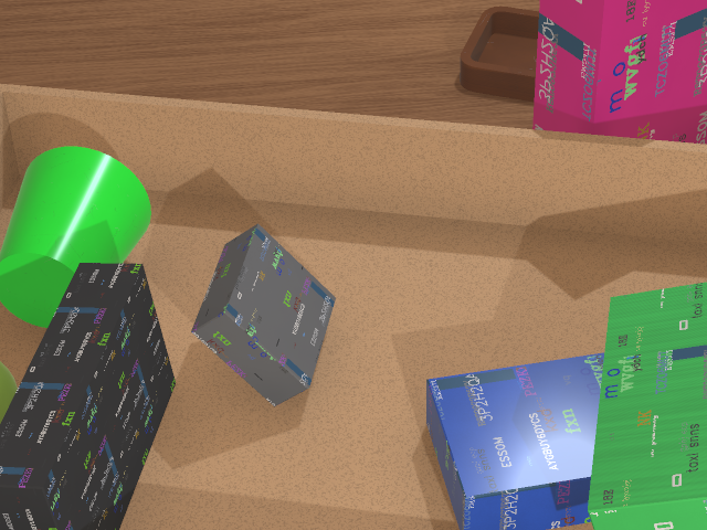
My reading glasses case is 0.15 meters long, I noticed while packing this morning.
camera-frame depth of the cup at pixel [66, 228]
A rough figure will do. I'd say 0.96 meters.
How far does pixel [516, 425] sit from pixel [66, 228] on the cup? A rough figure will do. They're about 0.29 meters apart.
